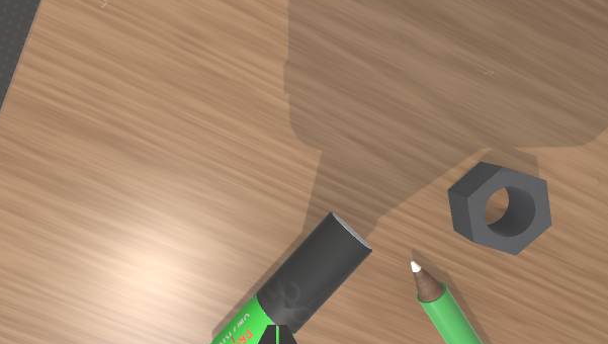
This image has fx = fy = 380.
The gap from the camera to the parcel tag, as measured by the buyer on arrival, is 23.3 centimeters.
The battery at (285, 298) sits 11.8 centimeters from the camera.
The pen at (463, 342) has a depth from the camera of 13.4 centimeters.
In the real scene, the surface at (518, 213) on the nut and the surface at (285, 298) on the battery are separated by 8.3 centimeters, point to point.
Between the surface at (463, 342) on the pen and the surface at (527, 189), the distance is 5.5 centimeters.
